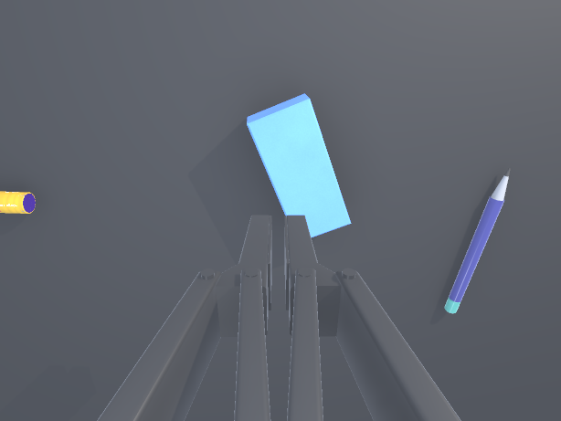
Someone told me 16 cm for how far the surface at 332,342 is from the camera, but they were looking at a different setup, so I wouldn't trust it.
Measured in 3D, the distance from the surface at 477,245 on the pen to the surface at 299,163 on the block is 16 cm.
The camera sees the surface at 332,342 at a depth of 31 cm.
